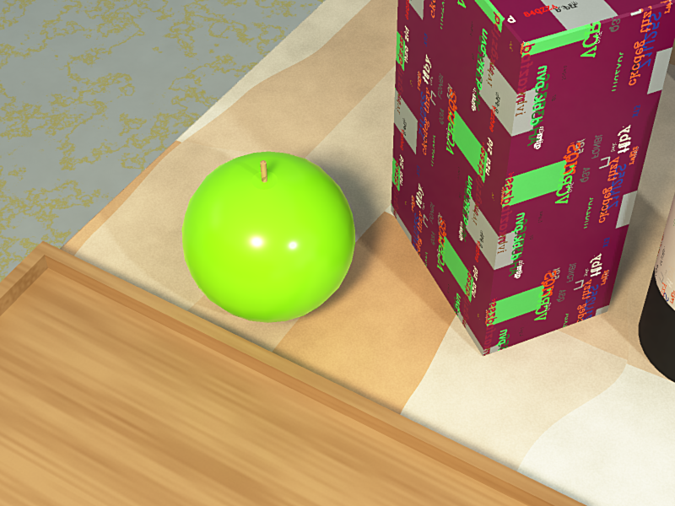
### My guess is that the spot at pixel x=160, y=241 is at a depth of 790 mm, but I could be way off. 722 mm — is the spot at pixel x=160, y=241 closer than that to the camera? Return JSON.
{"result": true}

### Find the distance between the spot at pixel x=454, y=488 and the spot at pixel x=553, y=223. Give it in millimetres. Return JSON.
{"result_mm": 111}

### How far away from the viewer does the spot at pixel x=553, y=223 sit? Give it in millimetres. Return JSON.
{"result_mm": 479}

